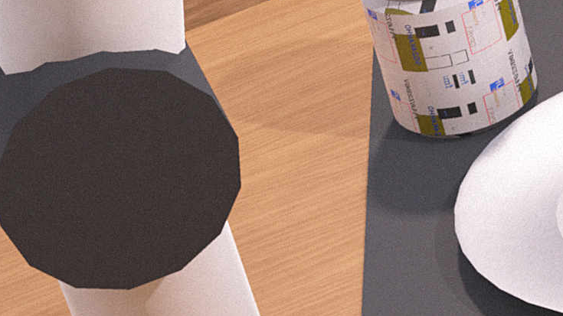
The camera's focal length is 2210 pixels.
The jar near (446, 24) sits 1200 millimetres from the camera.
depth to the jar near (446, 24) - 1200 millimetres.
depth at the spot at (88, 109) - 884 millimetres.
